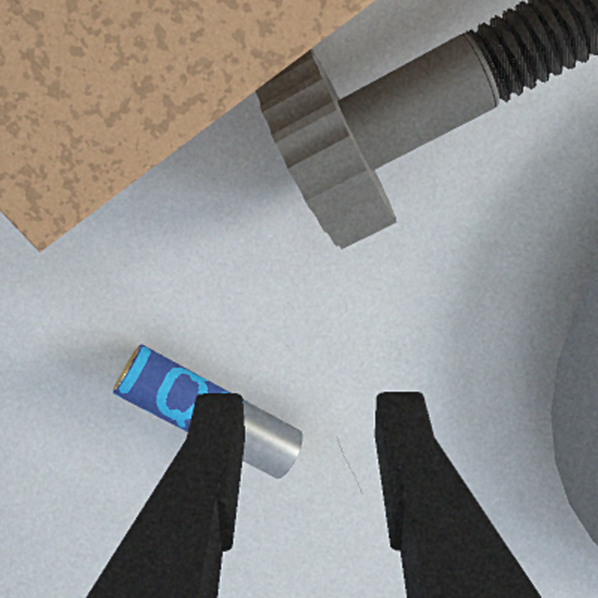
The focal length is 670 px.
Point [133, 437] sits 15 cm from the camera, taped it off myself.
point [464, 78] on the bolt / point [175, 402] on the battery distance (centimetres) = 8
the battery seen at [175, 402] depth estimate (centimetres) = 13
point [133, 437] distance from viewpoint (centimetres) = 15
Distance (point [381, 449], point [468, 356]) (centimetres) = 5
